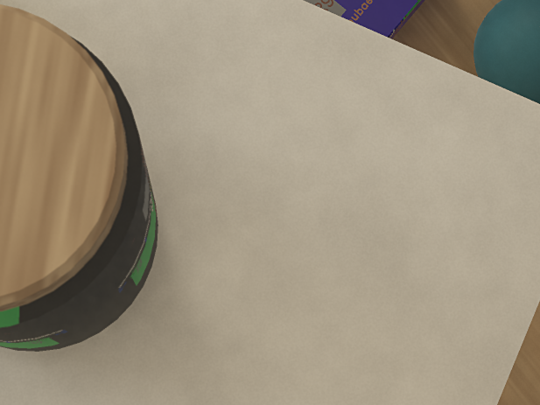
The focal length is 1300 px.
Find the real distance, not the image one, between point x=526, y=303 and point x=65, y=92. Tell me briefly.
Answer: approx 0.205 metres
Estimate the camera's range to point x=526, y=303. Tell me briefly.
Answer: 0.453 metres, roughly.
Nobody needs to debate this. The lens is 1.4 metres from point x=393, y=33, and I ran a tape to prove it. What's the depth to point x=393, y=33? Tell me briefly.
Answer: 1.4 metres from the camera.
